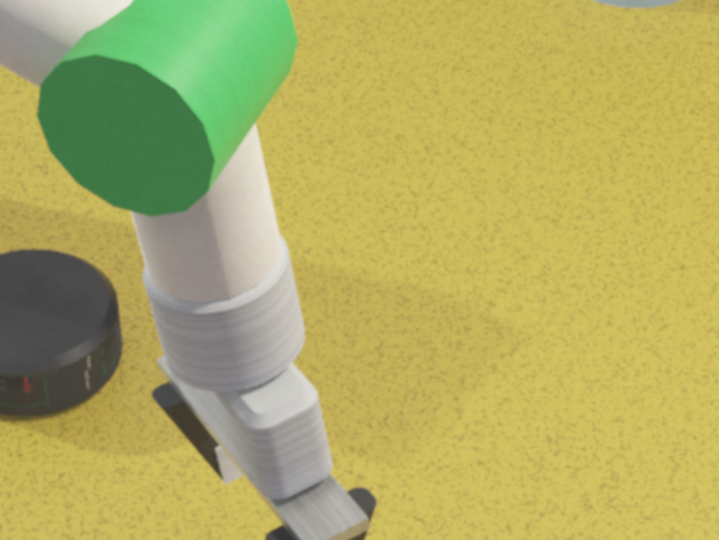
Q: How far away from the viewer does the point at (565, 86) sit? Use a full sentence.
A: The camera depth at the point at (565, 86) is 112.6 centimetres.
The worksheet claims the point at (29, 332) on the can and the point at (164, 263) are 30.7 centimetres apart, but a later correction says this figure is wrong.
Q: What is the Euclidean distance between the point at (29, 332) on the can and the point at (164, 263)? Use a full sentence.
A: The direct distance between the point at (29, 332) on the can and the point at (164, 263) works out to 31.1 centimetres.
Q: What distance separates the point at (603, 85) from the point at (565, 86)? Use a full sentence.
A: Taking depth into account, the point at (603, 85) and the point at (565, 86) are 2.1 centimetres apart.
